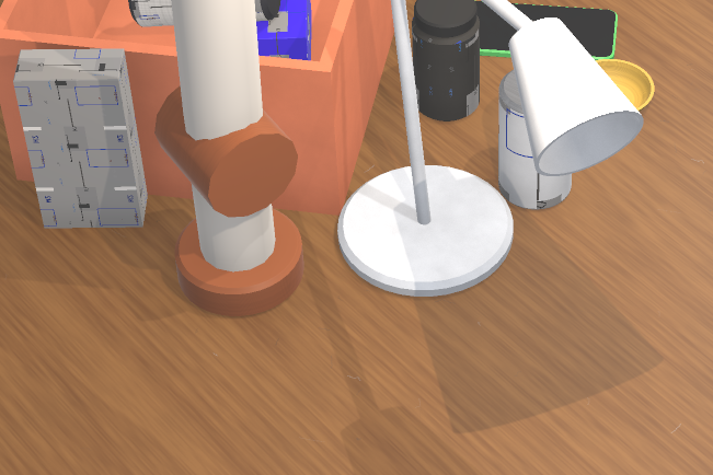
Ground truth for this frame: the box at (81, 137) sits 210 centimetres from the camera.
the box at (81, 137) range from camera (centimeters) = 210
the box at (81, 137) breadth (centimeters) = 11
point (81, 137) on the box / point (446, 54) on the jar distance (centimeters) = 40
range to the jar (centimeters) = 223
